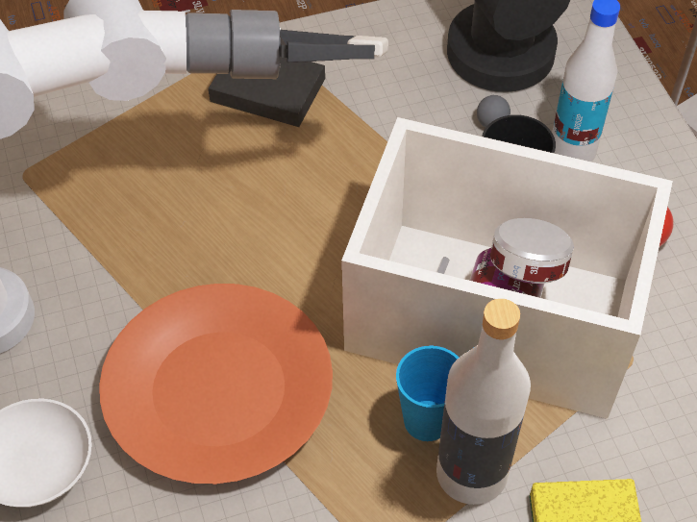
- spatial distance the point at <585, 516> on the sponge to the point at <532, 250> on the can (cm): 27.8
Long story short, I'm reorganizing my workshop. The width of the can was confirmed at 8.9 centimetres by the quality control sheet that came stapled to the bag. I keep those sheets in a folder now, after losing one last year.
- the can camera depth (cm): 126.8
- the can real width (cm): 8.9
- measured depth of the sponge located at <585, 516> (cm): 123.4
